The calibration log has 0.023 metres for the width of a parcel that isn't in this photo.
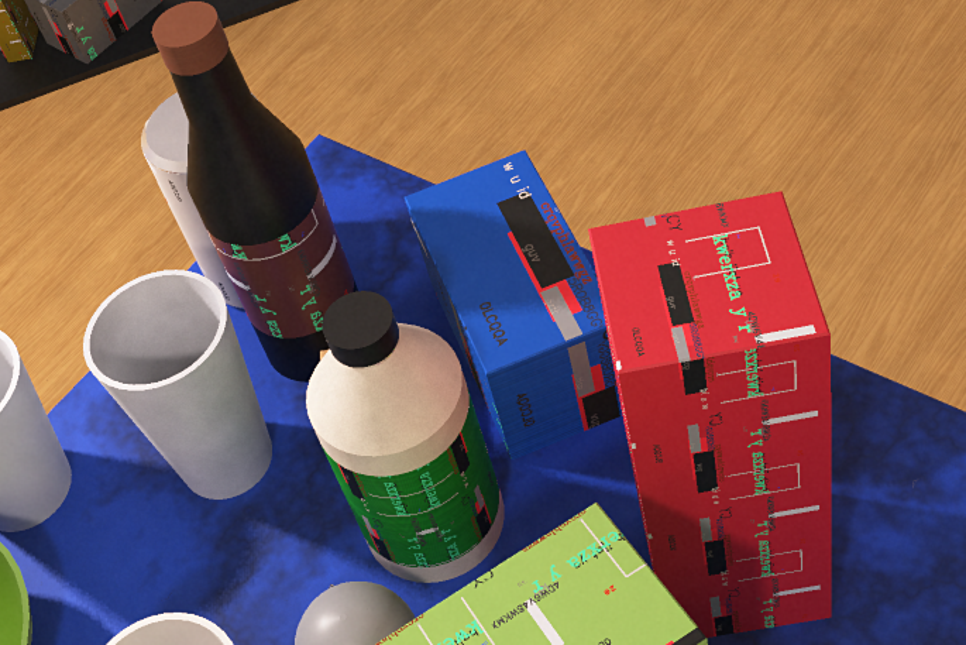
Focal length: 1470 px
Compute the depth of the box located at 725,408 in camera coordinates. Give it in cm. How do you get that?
Real size ≈ 7.2 cm
Endpoints: (628, 437), (829, 399)
Size in pixels = √((829 − 628)² + (437 − 399)²) = 205 px
Depth = focal length × real size / size in pixels = 1470 × 7.2 / 205 = 51.6 cm
